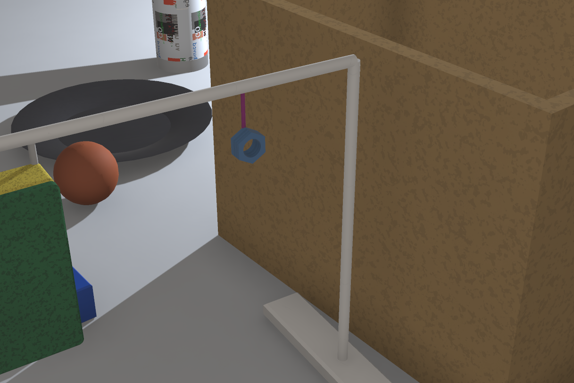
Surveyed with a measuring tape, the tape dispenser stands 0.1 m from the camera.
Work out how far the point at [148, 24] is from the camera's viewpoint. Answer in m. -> Roughly 1.204 m from the viewpoint.
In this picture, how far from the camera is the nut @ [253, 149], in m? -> The nut @ [253, 149] sits about 0.458 m away.
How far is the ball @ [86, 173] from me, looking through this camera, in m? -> That's 0.741 m.
